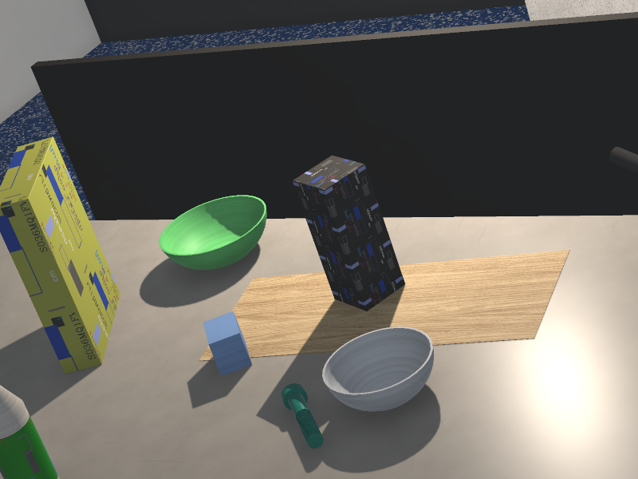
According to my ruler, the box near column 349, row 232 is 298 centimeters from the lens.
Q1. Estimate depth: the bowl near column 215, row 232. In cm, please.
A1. 349

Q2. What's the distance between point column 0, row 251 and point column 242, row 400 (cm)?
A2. 110

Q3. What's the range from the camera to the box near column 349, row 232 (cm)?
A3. 298

